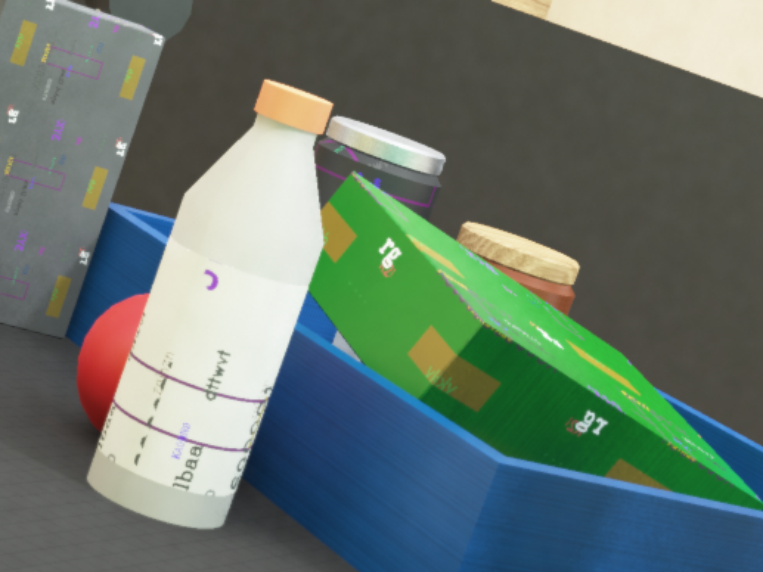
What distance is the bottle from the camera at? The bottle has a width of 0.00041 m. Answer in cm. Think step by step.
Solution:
0.00041 m can't be right, so I'll go by the picture.
Physical span ≈ 6.0 cm
Edges: (154, 279), (292, 327)
Apparent span = √((292 − 154)² + (327 − 279)²) = 146 px
Focal length ≈ 2170 px
Distance from the camera = focal length × physical span ÷ apparent span = 2170 × 6.0 ÷ 146 = 89.2 cm
